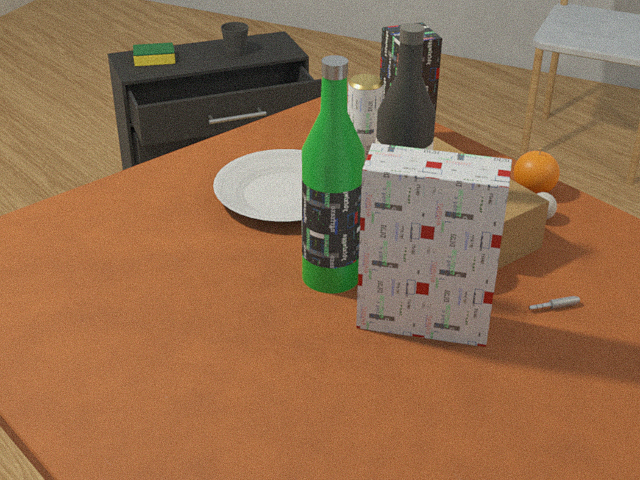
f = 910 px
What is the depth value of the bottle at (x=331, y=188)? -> 1.073 meters
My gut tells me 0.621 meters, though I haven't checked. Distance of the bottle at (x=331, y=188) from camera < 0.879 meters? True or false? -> false
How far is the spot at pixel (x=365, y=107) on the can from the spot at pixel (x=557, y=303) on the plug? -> 0.439 meters
